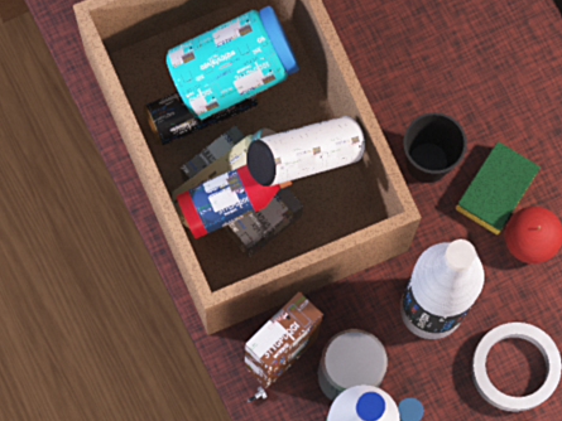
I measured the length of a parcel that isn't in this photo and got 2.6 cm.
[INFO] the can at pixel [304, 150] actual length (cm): 14
